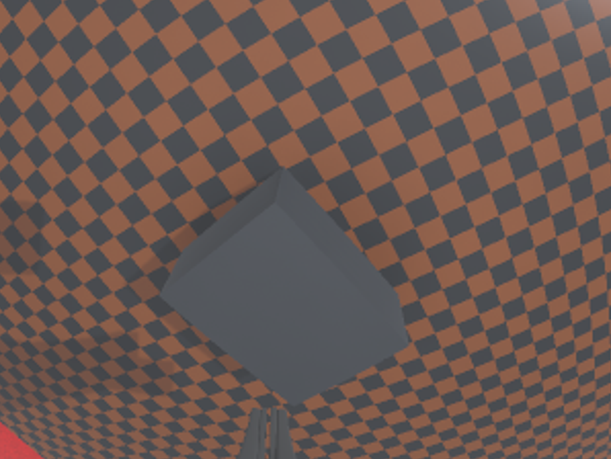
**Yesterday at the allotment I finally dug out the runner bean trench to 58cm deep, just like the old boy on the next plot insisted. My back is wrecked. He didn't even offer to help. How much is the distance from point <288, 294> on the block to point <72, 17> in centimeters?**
Roughly 12.5cm

